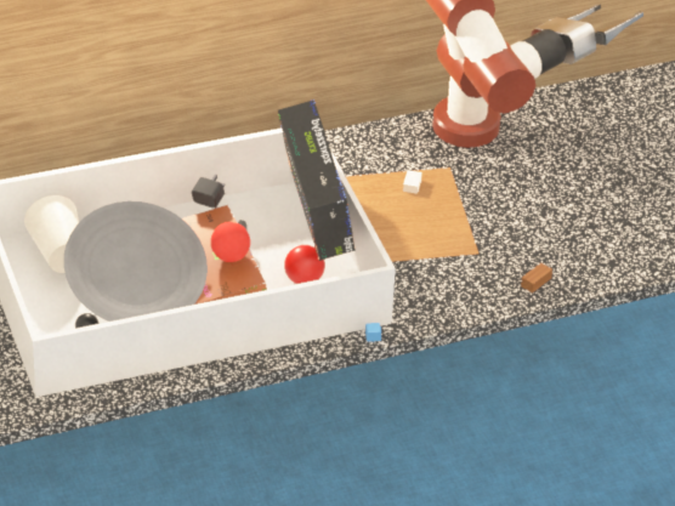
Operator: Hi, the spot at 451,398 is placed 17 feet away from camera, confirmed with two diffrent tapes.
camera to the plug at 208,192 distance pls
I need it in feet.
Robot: 14.3 feet
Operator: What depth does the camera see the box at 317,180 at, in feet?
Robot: 13.9 feet
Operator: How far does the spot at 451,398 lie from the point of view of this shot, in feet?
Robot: 17 feet
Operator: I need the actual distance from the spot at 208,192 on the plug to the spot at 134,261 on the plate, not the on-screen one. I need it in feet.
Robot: 0.6 feet
